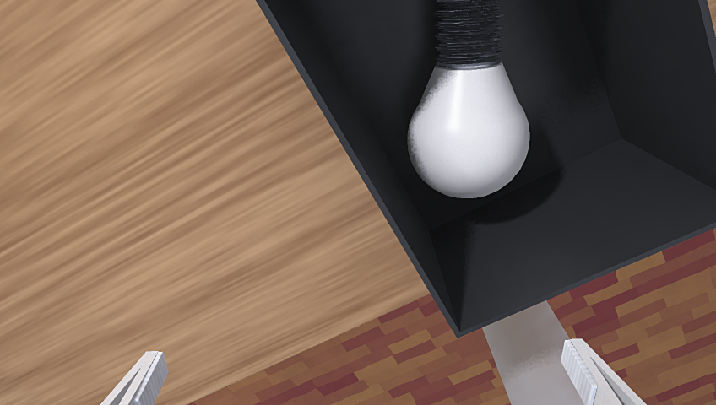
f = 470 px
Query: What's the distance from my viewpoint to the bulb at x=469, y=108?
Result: 17 cm
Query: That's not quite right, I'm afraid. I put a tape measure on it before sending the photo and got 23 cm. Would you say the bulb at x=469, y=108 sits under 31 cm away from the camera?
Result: yes
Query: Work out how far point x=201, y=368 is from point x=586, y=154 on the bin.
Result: 32 cm
